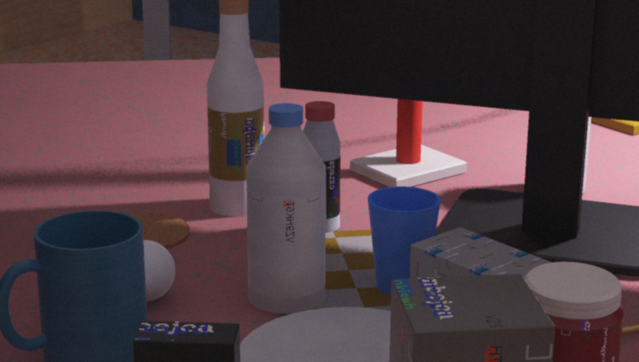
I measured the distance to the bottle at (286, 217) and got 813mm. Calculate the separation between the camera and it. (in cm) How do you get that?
Distance from the camera = 81.3 cm (as stated)
Answer: 81.3 cm
